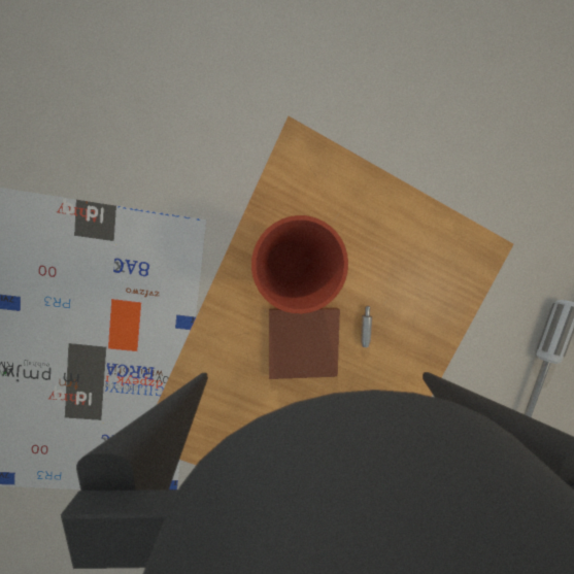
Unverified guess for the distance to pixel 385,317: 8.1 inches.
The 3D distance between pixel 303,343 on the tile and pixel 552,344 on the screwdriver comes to 10.9 inches.
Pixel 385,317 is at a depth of 11.1 inches.
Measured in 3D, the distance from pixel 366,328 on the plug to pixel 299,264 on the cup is 3.8 inches.
